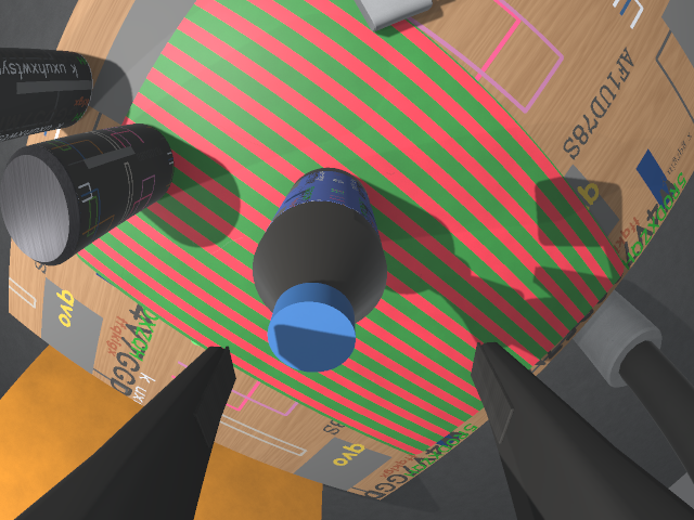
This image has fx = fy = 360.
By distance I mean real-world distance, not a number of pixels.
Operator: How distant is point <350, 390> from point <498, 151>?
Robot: 254 mm.
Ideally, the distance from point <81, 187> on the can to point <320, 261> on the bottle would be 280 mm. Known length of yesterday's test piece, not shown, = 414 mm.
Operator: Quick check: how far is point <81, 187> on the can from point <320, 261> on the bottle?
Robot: 124 mm.
